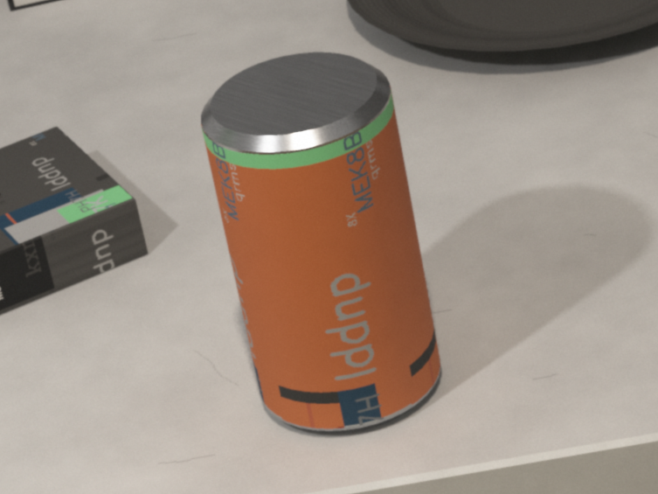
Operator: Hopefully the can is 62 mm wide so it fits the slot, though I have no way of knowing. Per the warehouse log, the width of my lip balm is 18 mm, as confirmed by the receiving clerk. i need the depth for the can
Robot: About 995 mm.
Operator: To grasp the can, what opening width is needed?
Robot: About 65 mm.
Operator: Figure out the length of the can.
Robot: About 134 mm.
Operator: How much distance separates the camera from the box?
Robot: About 1159 mm.
